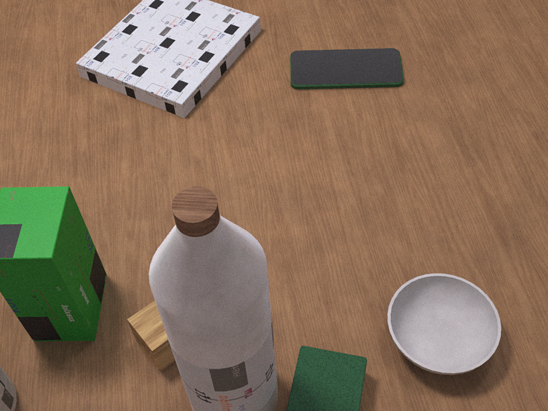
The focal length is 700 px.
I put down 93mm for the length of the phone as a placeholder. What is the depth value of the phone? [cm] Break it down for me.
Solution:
True size ≈ 15.5 cm
Opposite edges: (291, 70), (402, 67)
Size in pixels = √((402 - 291)² + (70 - 67)²) = 111 px
Distance from the camera = focal length × true size / size in pixels = 700 × 15.5 / 111 = 97.7 cm
